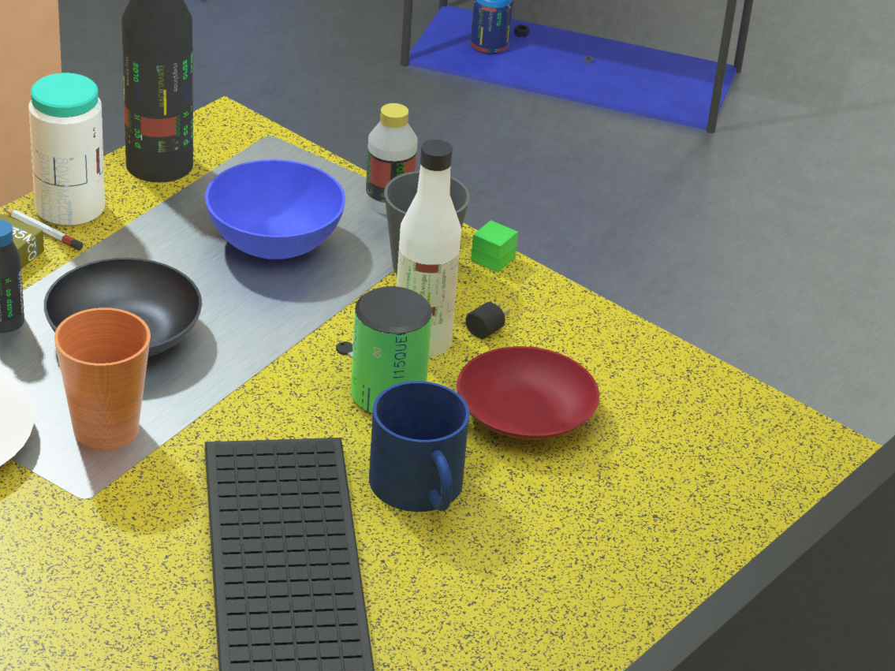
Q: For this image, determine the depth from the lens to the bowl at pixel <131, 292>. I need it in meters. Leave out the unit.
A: 2.2
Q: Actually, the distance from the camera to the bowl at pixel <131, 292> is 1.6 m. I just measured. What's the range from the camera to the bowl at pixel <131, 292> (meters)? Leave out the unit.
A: 1.6
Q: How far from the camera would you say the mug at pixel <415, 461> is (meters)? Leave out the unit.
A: 1.4
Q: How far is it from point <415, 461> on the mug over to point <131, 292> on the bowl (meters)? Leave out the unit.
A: 0.3
